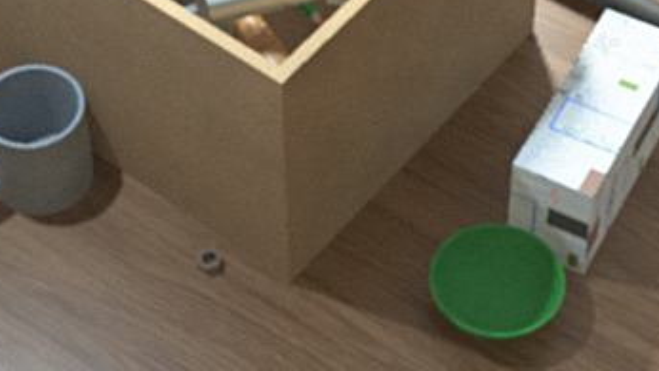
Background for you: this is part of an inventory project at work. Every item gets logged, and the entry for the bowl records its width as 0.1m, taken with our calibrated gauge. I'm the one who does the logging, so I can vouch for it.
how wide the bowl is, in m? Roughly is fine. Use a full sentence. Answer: The bowl measures 0.1m across.
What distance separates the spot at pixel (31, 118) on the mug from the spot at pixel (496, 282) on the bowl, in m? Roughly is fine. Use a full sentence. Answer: A straight line from the spot at pixel (31, 118) on the mug to the spot at pixel (496, 282) on the bowl would be 0.4m long.
